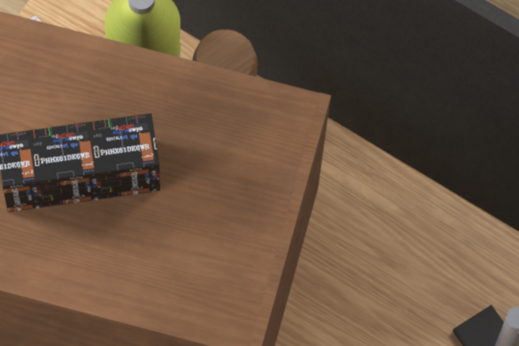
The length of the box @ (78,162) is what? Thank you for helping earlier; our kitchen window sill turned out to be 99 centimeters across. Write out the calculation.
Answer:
Depth ≈ 305.7 cm
Edges: (1, 173), (156, 151)
Span in pixels = √((156 - 1)² + (173 - 151)²) = 157 px
Focal length ≈ 2860 px
Physical span = depth · span in pixels / focal length = 305.7 · 157 / 2860 = 16.8 cm
